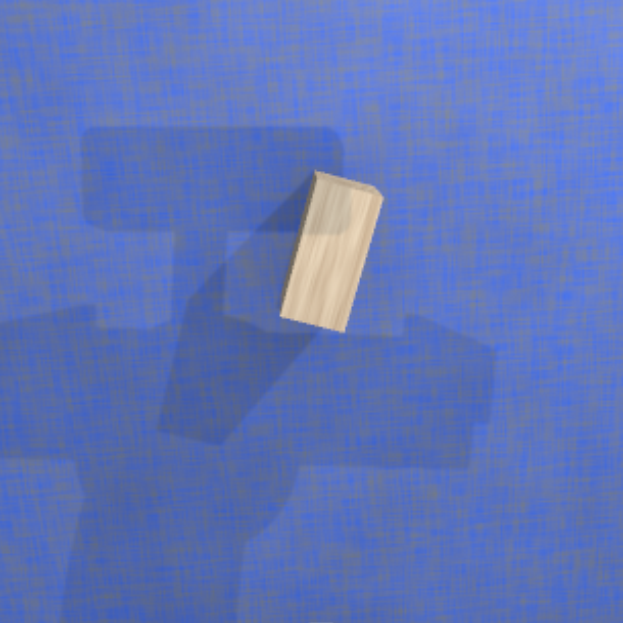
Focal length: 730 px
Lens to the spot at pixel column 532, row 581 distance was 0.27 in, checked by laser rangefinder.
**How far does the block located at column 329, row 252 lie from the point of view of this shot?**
That's 12.2 in.

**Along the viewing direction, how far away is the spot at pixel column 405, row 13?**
12.4 in.

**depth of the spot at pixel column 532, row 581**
Roughly 15.7 in. The 0.27 in figure must have the wrong number or unit.

